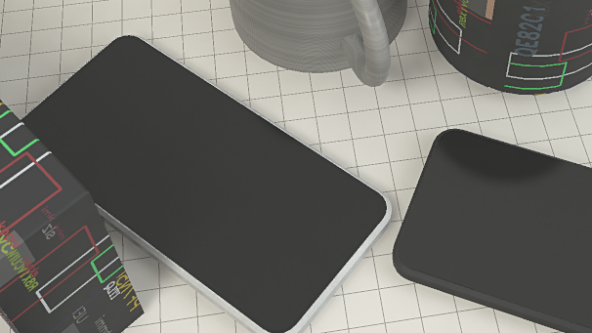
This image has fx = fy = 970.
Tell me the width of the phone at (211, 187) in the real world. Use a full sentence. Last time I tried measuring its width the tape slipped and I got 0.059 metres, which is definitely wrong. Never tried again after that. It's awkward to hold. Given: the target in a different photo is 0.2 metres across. The phone at (211, 187) has a width of 0.076 metres.
